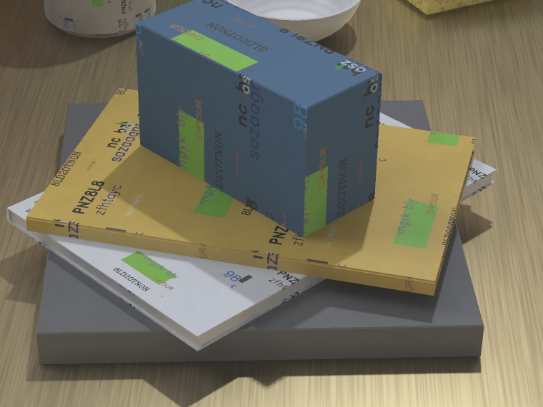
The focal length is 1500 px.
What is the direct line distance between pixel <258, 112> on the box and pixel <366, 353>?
145 millimetres

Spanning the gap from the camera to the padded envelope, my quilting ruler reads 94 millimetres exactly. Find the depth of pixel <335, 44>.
1143 millimetres

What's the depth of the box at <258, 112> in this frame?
833 millimetres

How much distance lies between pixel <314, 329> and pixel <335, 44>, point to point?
384 millimetres

